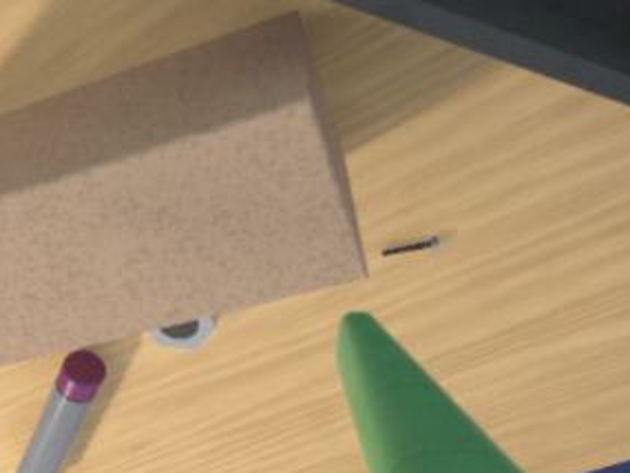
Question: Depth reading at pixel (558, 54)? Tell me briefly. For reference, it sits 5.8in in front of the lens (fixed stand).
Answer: 5.8in from the camera.

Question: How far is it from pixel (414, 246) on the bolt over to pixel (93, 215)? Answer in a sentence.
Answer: I get 4.7in.

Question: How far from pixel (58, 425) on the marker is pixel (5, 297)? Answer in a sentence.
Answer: I get 4.6in.

